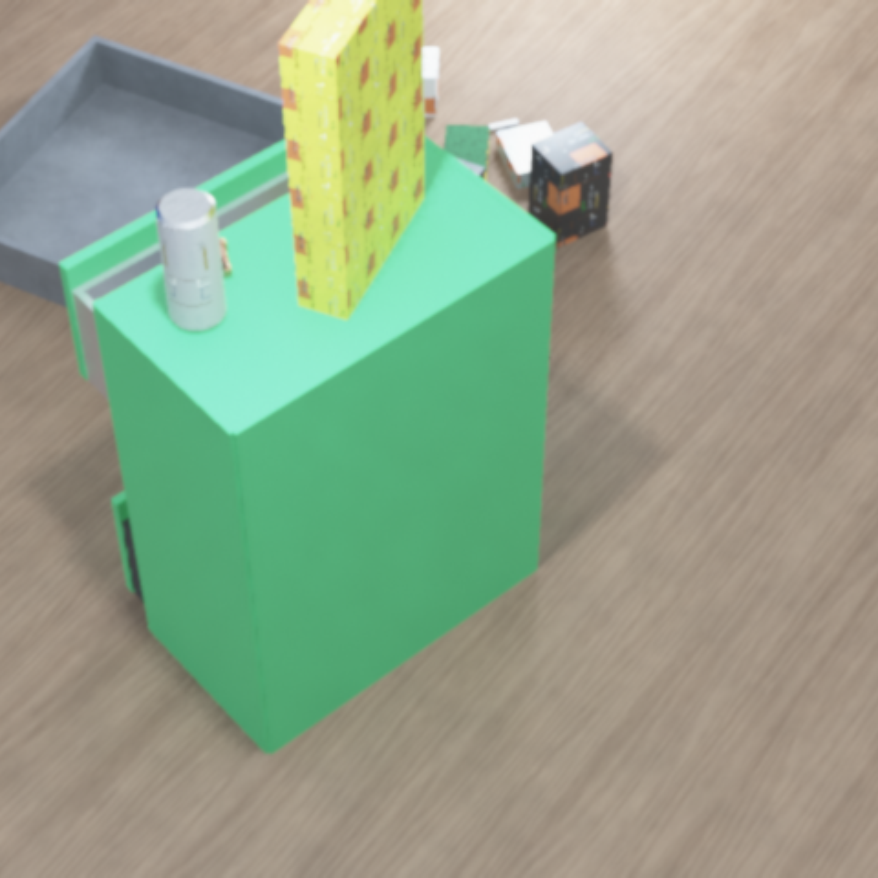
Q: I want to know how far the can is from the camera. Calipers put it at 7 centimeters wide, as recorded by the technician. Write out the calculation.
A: Actual span = 7.0 cm (given)
Endpoints: (162, 262), (220, 256)
Span in pixels = sqrt((220 - 162)^2 + (262 - 256)^2) = 58 px
Focal length ≈ 2140 px
Distance from the camera = focal length * actual span / span in pixels = 2140 * 7.0 / 58 = 258.3 cm
